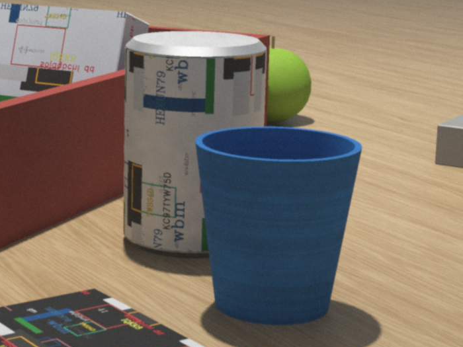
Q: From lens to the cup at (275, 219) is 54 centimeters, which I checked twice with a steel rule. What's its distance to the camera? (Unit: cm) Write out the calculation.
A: Depth ≈ 54.0 cm, as given
No estimate is needed, so the answer is 54.0 cm.
